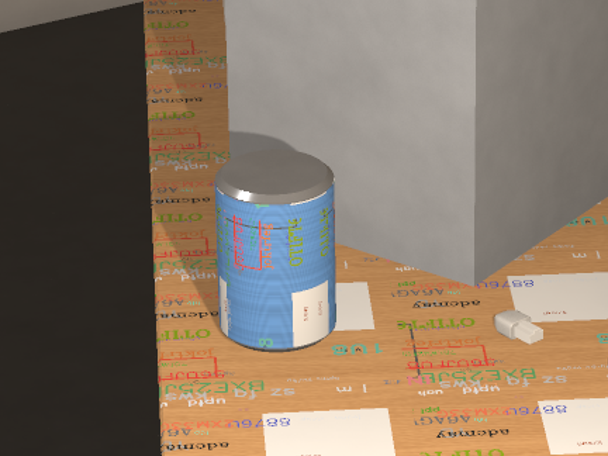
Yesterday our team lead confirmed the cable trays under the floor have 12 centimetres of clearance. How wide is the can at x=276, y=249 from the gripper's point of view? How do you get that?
Depth ≈ 205.6 cm
Edges: (217, 251), (334, 249)
Size in pixels = √((334 - 217)² + (251 - 249)²) = 117 px
Focal length ≈ 3300 px
Actual size = depth × size in pixels / focal length = 205.6 × 117 / 3300 = 7.3 cm
